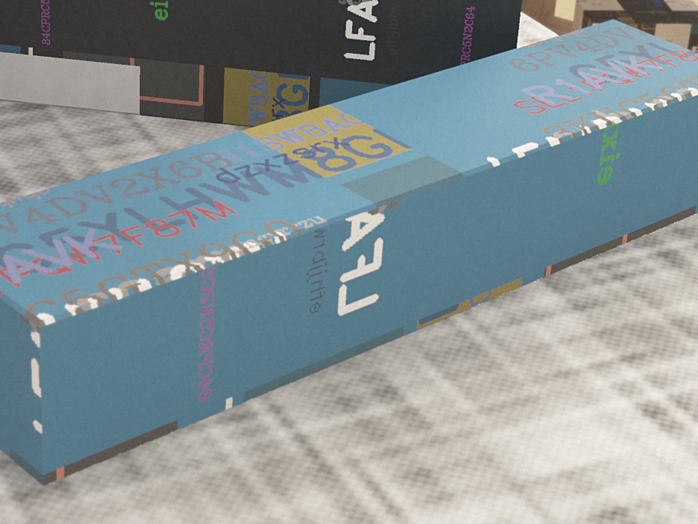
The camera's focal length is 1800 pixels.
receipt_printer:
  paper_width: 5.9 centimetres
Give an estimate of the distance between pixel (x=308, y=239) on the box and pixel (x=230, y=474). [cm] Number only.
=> 5
